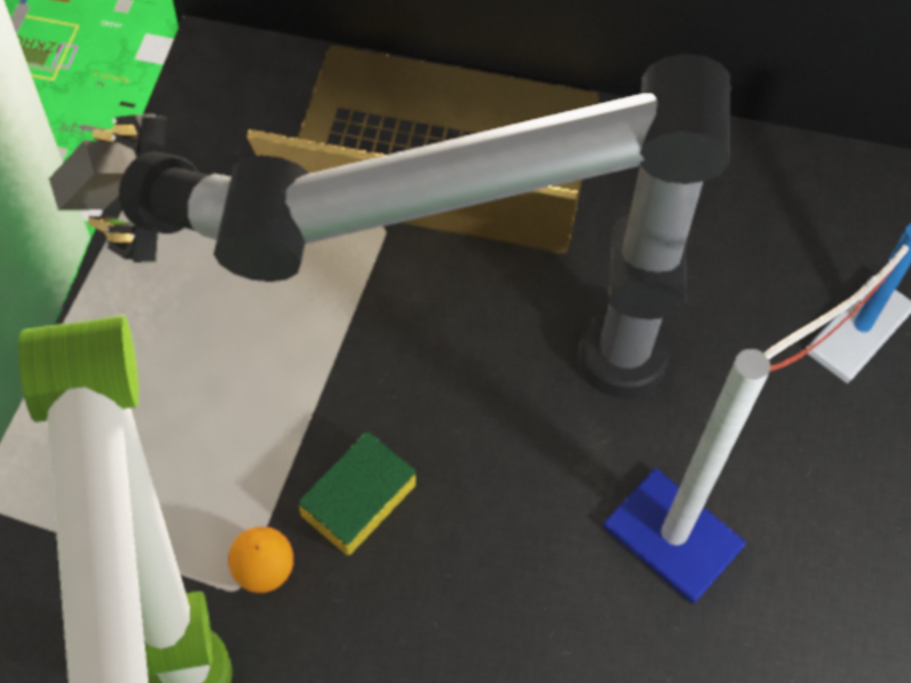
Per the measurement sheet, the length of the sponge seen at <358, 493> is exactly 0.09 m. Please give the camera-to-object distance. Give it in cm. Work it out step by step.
Real size ~ 9.0 cm (your figure)
Edge pixels: (321, 531), (393, 454)
Size in pixels = sqrt((393 - 321)**2 + (531 - 454)**2) = 105 px
Focal length ~ 1410 px
Depth = focal length * real size / size in pixels = 1410 * 9.0 / 105 = 120.9 cm
